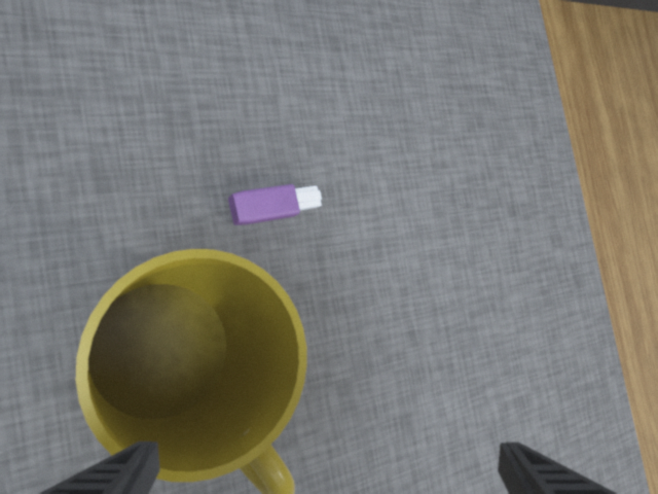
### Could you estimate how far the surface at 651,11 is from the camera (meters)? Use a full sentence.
Along the camera's viewing axis, the surface at 651,11 is 1.572 meters out.

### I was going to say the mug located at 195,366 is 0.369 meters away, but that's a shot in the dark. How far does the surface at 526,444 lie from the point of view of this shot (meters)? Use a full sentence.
The distance from the camera to the surface at 526,444 is 0.347 meters.

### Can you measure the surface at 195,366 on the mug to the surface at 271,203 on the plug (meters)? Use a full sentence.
The vector from the surface at 195,366 on the mug to the surface at 271,203 on the plug has a length of 0.095 meters.

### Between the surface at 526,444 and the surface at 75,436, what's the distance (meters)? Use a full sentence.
The vector from the surface at 526,444 to the surface at 75,436 has a length of 0.28 meters.

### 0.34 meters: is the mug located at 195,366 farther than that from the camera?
Nope.

